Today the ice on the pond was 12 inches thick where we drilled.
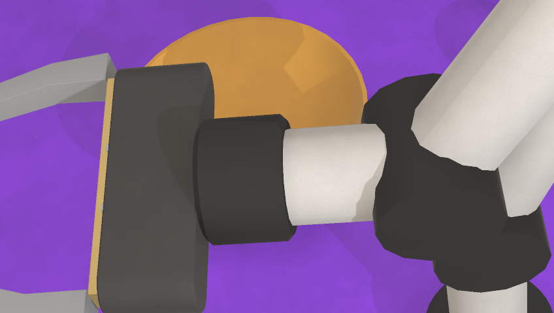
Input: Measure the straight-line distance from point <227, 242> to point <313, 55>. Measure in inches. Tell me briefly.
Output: Straight-line distance, point <227, 242> to point <313, 55>: 14.2 inches.
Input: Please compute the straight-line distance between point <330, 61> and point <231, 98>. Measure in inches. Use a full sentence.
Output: Point <330, 61> and point <231, 98> are 3.4 inches apart.
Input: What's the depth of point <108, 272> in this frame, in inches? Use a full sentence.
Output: Point <108, 272> sits 23.9 inches from the camera.
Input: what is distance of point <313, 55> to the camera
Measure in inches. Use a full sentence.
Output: The z-distance from the camera to point <313, 55> is 38 inches.
